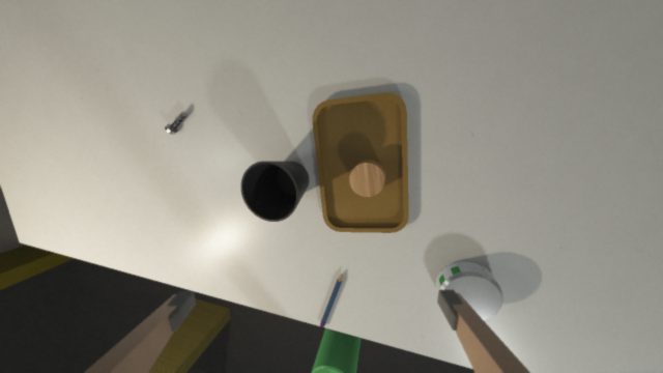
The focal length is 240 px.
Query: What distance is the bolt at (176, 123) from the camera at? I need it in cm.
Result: ~41.1 centimeters
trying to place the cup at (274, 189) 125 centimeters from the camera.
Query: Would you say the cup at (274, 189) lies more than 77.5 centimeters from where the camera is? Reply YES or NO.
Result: NO
